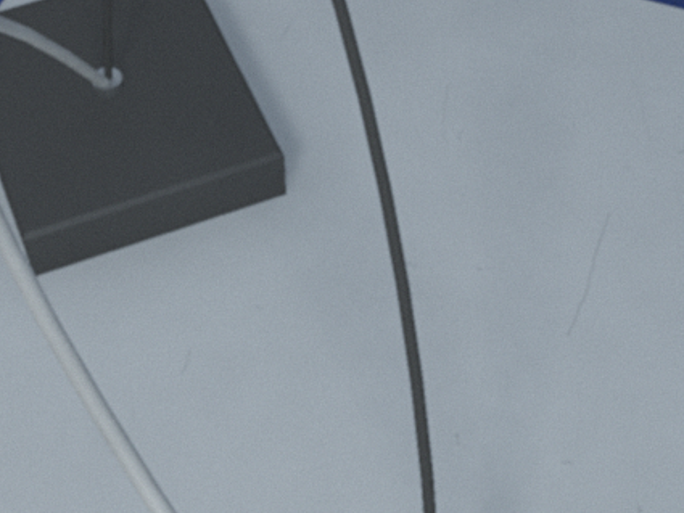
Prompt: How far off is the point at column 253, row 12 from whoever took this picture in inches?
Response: 26.1 inches from the camera.

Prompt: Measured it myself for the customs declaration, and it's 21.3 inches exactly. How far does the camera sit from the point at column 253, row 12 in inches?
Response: I'll go with the given 21.3 inches.

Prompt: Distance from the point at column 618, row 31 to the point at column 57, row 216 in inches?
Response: I get 9 inches.

